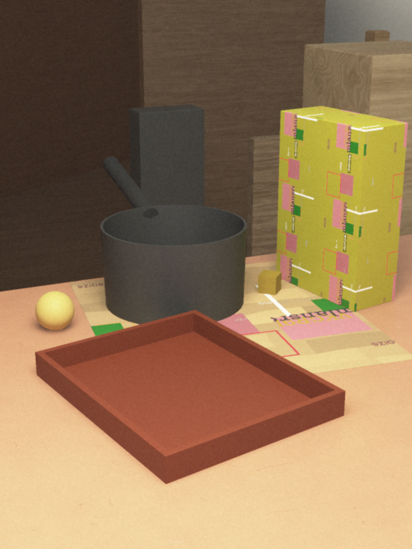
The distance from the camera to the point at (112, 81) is 521 cm.
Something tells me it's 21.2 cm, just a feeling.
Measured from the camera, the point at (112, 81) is 521 cm away.
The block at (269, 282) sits 106.8 cm from the camera.
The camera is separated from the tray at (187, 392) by 82.5 cm.
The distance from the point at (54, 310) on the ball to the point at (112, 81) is 443.9 cm.
